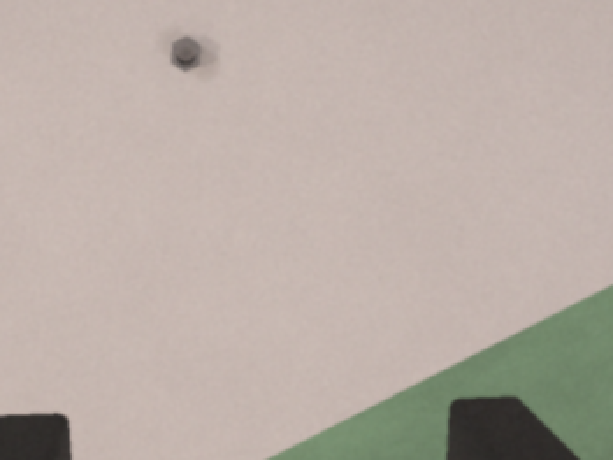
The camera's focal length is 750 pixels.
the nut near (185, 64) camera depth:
251 millimeters
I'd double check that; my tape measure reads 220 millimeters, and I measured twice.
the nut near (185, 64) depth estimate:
220 millimeters
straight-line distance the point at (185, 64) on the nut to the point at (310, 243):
82 millimeters
